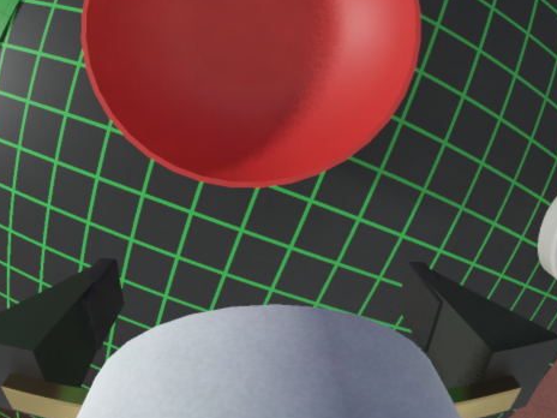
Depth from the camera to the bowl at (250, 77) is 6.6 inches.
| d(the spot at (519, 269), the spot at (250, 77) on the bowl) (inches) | 8.3 |
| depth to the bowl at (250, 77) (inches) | 6.6 |
